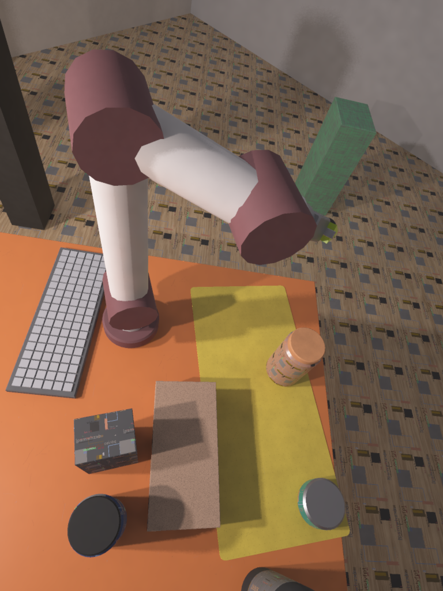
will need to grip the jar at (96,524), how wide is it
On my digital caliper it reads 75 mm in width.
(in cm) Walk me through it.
True span = 7.5 cm (as stated)
Answer: 7.5 cm
